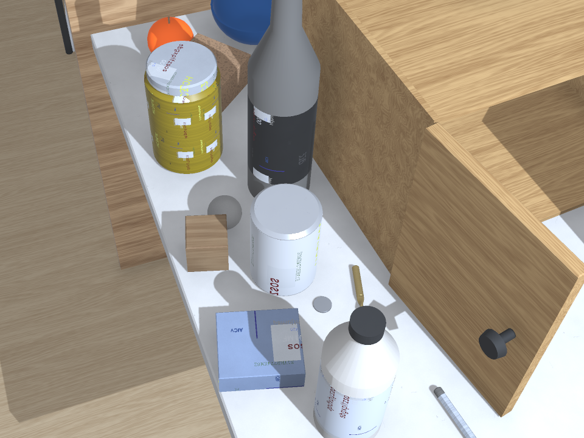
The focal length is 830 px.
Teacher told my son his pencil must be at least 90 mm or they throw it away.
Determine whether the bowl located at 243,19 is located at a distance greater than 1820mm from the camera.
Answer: no
